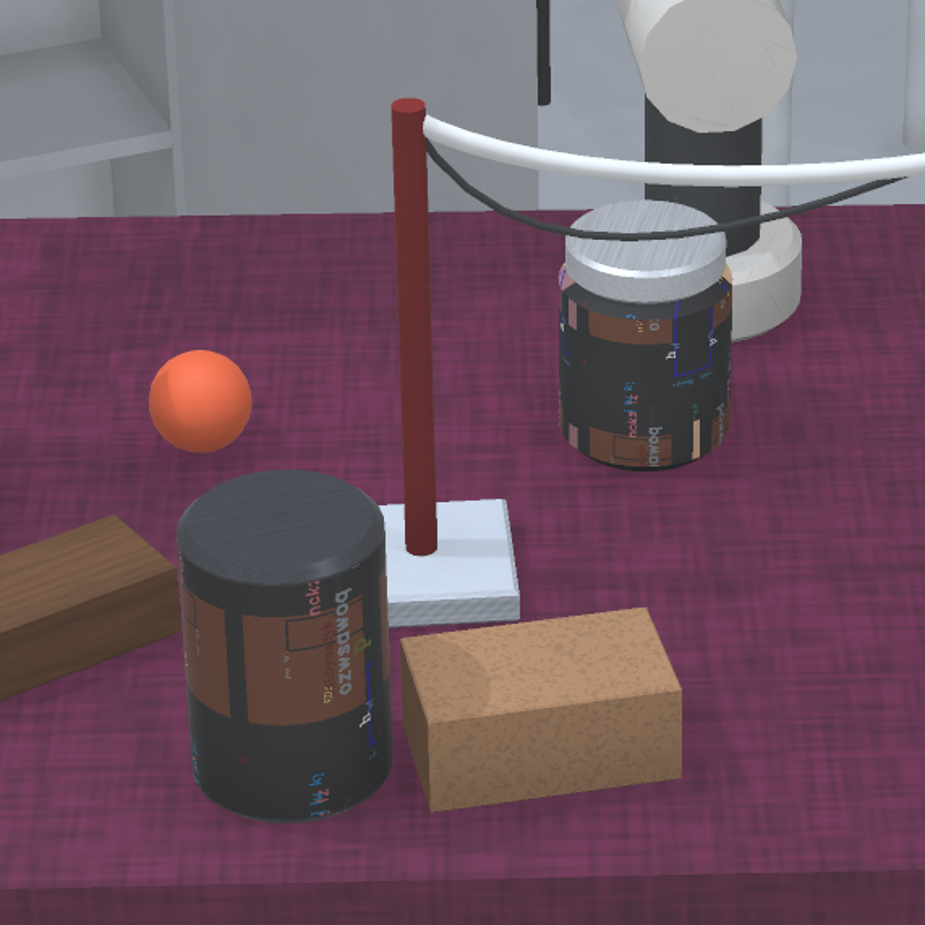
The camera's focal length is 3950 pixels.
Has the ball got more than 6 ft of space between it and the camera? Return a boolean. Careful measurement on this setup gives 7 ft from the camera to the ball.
true

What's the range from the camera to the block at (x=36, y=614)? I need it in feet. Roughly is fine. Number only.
6

